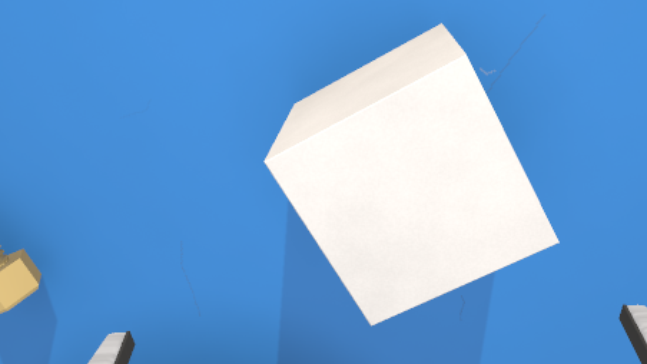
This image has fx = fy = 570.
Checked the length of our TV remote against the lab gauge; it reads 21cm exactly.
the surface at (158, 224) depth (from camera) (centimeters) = 24
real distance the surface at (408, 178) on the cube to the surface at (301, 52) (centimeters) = 7
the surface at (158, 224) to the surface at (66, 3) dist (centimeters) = 9
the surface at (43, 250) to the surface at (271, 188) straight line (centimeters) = 10
